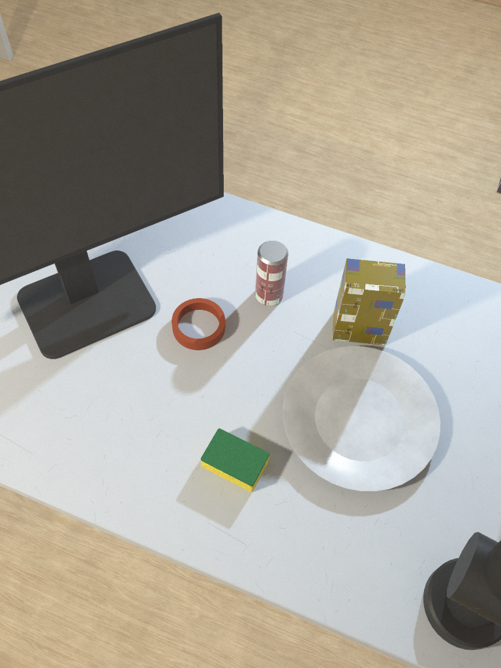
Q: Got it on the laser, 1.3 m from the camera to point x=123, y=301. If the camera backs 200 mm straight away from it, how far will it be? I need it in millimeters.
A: That comes to 1500 mm.
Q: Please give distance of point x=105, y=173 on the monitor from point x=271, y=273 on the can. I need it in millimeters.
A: 337 mm
